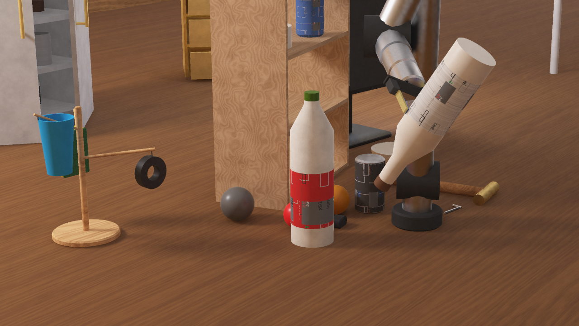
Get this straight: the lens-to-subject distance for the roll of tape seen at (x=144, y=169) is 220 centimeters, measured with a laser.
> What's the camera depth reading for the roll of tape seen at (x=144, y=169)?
220 centimeters
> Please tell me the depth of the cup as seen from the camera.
around 216 centimeters
